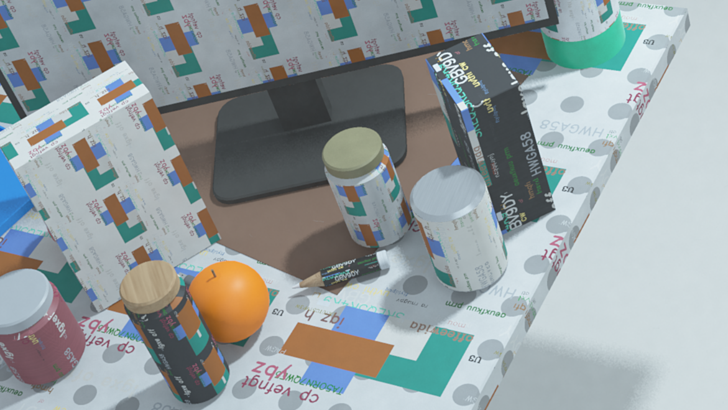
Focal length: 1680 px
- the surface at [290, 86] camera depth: 6 ft.
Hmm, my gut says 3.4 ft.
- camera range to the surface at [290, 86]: 6 ft.
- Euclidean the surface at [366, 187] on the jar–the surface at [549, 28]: 1 ft.
